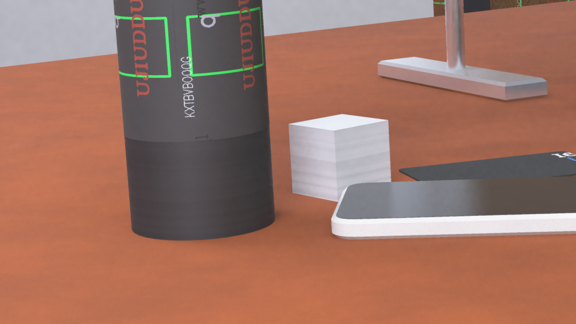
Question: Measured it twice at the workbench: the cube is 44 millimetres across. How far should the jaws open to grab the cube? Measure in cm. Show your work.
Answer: True size ≈ 4.4 cm (from the question)
There's nothing to calculate: the width is 4.4 cm.
